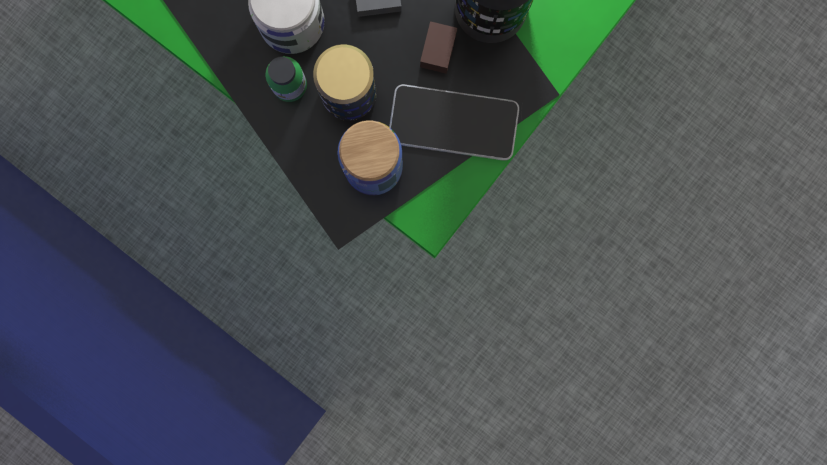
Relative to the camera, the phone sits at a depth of 1.37 m.
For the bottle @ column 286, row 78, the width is 0.04 m.
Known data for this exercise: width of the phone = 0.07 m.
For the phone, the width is 0.07 m.
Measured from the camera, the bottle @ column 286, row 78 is 1.24 m away.
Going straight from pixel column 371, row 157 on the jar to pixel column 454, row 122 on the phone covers 0.17 m.
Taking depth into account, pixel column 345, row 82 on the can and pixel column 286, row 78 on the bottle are 0.08 m apart.
